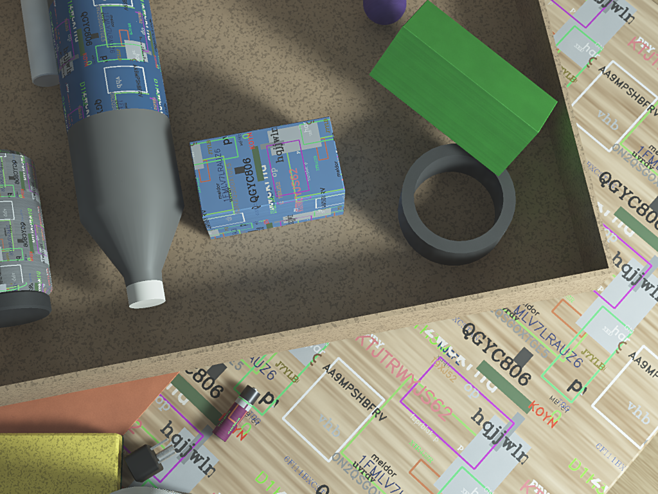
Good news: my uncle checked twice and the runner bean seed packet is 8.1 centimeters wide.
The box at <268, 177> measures 11.9 centimeters across.
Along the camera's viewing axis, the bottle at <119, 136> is 90.6 centimeters out.
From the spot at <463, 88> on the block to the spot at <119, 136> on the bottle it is 28.4 centimeters.
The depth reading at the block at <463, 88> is 89.7 centimeters.
